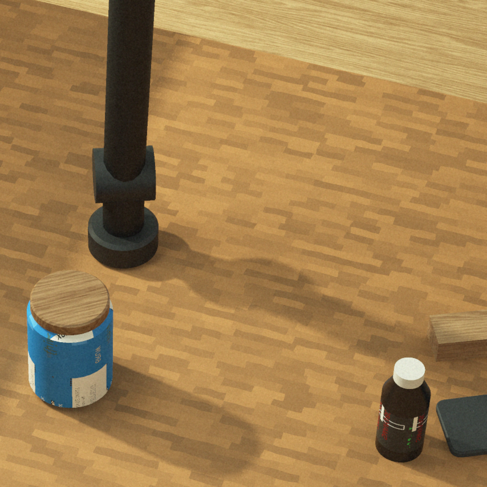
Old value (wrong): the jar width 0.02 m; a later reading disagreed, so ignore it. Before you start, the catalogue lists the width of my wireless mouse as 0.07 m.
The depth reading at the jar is 2.34 m.
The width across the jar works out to 0.09 m.
